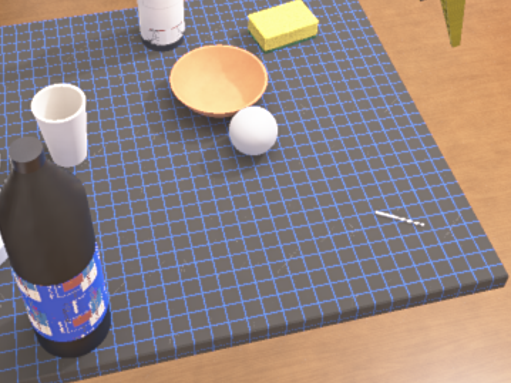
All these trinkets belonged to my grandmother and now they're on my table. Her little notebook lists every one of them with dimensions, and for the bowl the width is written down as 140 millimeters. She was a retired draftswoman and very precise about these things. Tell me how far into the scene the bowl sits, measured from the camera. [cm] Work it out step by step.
Real span ≈ 14.0 cm (as stated)
Opposite edges: (171, 81), (266, 81)
Span in pixels = 266 - 171 = 95 px
Focal length ≈ 790 px
Distance = focal length × real span / span in pixels = 790 × 14.0 / 95 = 116.4 cm
